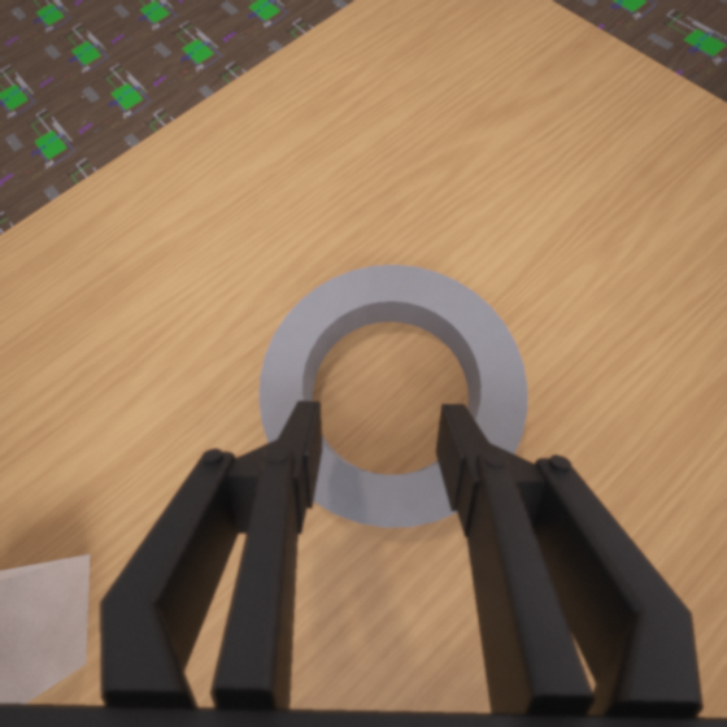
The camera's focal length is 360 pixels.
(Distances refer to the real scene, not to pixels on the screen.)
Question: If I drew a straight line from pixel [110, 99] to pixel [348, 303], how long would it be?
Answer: 204.3cm

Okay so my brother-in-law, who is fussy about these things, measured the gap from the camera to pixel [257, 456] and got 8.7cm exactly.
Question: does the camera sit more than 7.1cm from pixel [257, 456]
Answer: Yes

